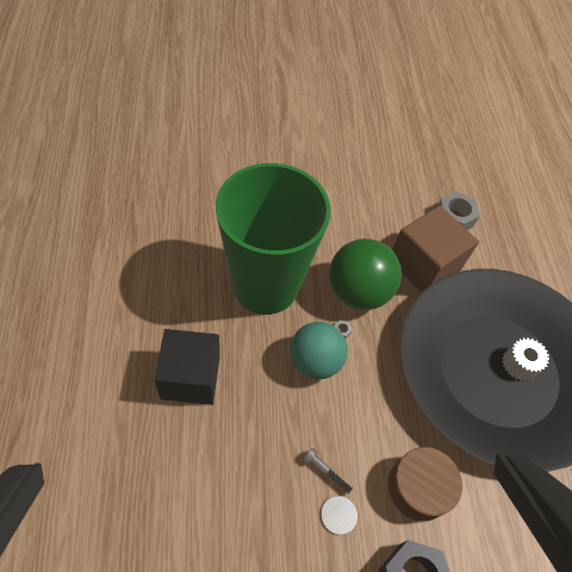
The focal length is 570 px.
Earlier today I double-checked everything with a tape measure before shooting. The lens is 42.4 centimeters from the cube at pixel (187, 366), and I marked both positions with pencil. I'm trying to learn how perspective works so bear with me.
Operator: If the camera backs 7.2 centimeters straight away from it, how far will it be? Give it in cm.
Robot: 49.6 centimeters
